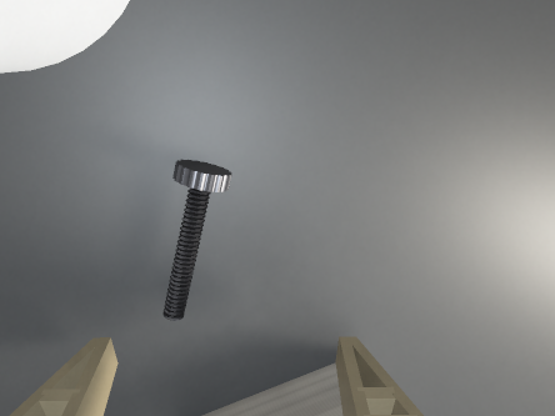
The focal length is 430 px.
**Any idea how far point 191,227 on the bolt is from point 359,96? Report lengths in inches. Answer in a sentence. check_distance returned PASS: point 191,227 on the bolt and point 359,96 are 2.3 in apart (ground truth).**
It comes to 2.3 in.

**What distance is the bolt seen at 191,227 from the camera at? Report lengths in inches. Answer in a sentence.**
That's 4.4 in.

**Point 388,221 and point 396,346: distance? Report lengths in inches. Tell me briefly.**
Straight line: 1.9 in.

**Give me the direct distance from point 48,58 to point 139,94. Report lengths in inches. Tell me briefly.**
0.9 in

